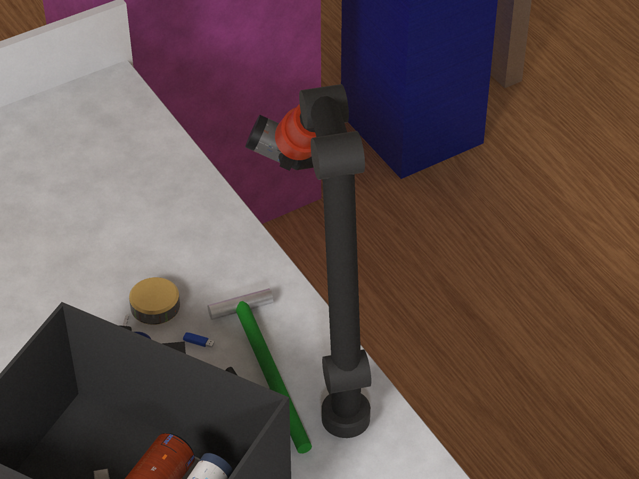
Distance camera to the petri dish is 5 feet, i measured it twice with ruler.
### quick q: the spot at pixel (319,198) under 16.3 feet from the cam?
yep

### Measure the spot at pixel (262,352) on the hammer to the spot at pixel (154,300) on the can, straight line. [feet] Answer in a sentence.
Going straight from the spot at pixel (262,352) on the hammer to the spot at pixel (154,300) on the can covers 0.7 feet.

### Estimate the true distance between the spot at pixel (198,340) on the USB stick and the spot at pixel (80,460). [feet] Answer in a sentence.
Taking depth into account, the spot at pixel (198,340) on the USB stick and the spot at pixel (80,460) are 1 foot apart.

